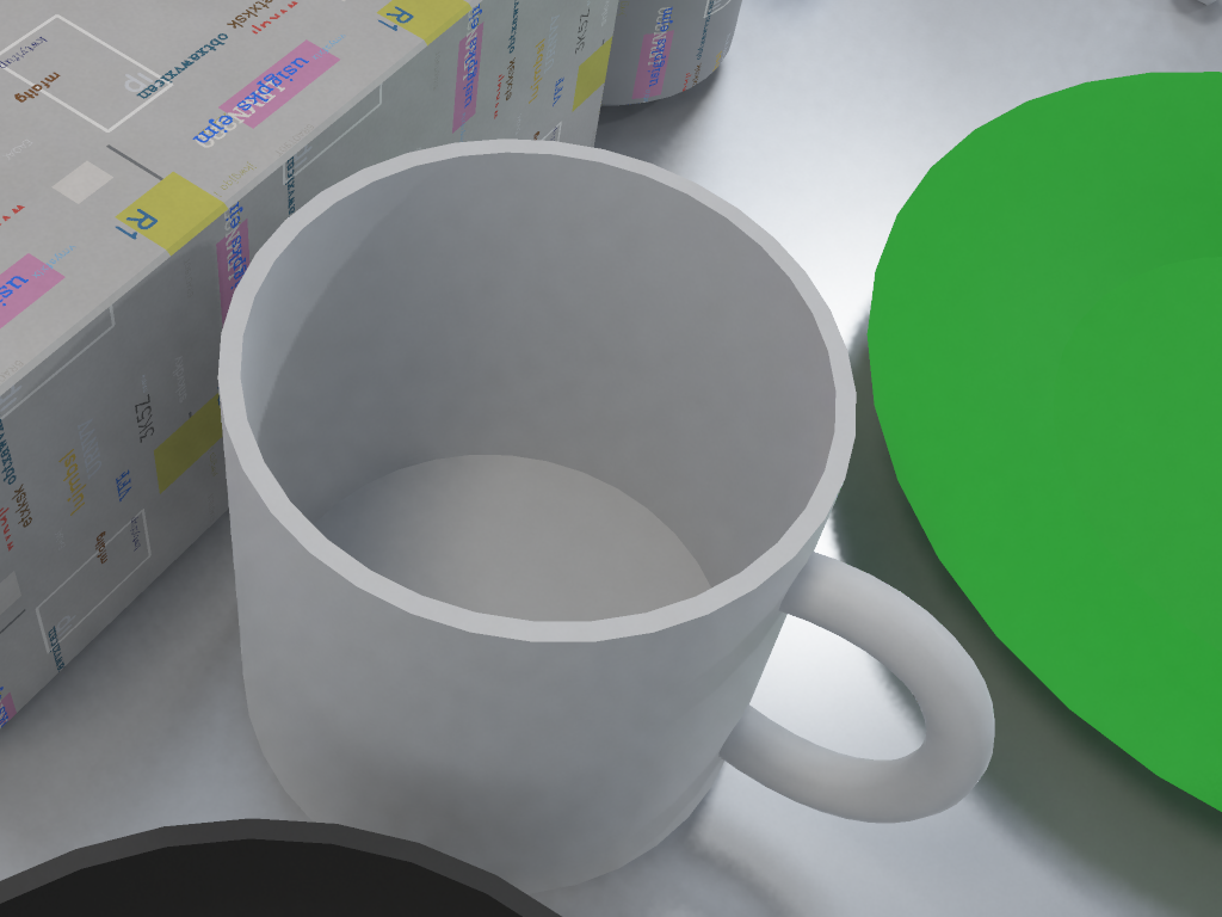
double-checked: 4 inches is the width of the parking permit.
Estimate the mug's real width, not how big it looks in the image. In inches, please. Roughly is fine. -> 4
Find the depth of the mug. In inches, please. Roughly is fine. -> 13
